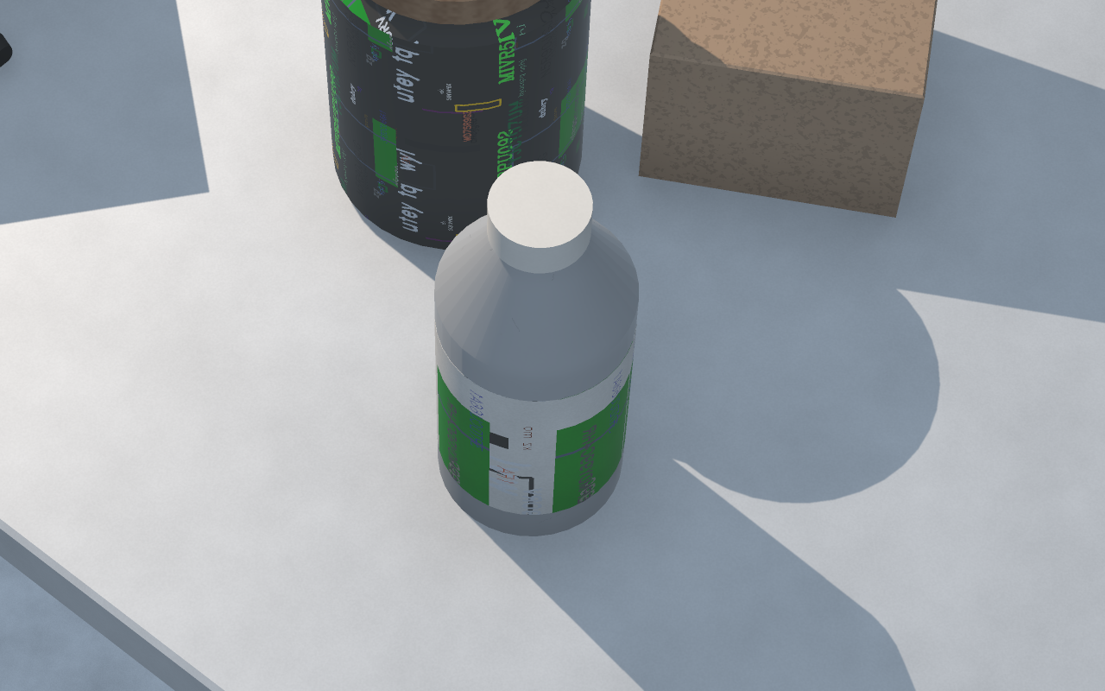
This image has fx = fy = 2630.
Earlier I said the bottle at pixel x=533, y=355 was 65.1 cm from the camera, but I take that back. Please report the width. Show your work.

Depth: about 78.8 cm
Edge pixels: (435, 348), (634, 348)
Size in pixels = 634 - 435 = 199 px
Actual size = depth * size in pixels / focal length = 78.8 * 199 / 2630 = 6.0 cm
